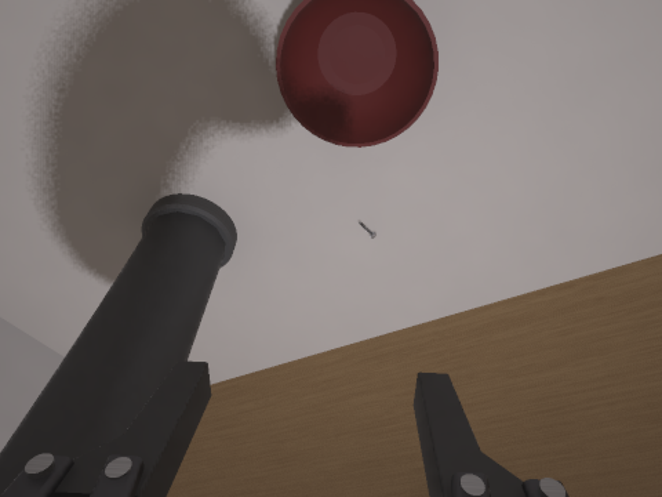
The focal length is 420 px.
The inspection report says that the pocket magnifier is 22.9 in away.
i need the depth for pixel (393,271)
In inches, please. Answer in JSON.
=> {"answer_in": 18.1}
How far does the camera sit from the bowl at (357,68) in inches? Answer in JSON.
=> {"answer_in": 12.4}
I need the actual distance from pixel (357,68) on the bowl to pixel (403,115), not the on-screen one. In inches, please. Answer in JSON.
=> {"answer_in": 2}
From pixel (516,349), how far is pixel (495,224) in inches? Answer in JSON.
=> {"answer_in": 51.7}
